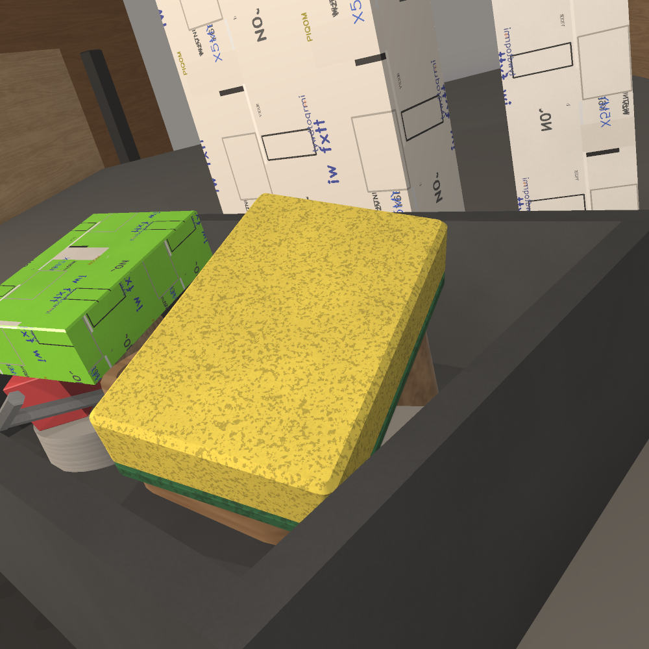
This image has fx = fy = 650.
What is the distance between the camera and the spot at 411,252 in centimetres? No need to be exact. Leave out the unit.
21

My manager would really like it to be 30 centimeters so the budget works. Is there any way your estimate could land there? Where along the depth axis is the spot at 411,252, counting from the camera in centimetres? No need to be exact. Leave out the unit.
21

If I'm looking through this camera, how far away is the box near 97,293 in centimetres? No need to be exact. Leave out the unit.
27

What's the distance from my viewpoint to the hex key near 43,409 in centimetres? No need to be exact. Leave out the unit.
28

